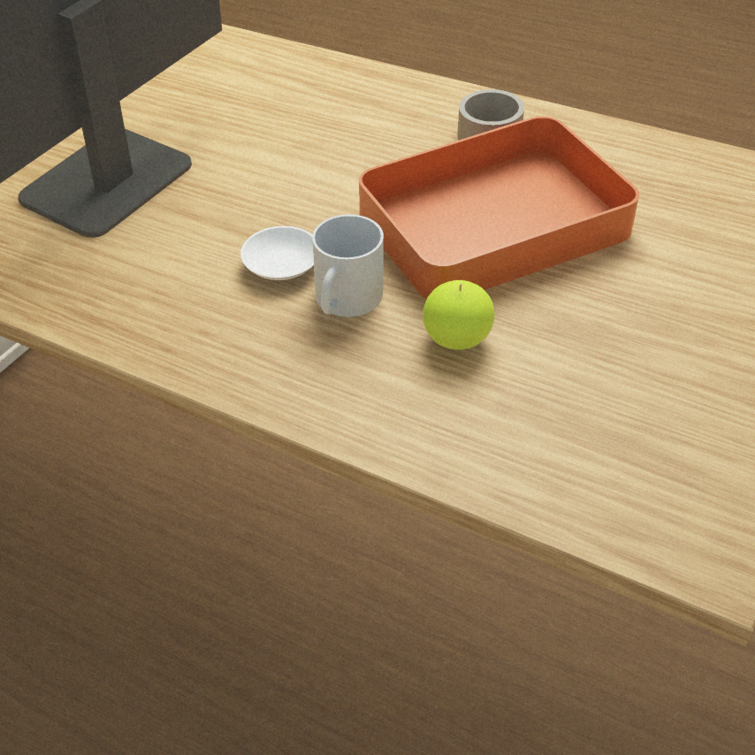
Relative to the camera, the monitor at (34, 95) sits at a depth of 1.47 meters.
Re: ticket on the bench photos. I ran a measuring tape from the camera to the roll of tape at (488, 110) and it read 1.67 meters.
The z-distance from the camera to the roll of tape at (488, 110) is 1.67 meters.
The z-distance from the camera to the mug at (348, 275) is 1.36 meters.
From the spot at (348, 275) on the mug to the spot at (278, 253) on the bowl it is 0.17 meters.
